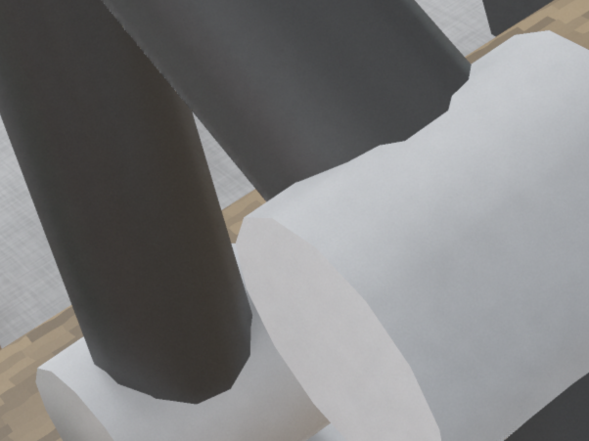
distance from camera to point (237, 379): 1071 millimeters.
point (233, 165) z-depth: 2749 millimeters.
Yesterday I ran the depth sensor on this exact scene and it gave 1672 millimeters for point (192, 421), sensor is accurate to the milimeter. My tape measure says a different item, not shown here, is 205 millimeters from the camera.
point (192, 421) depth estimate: 1672 millimeters.
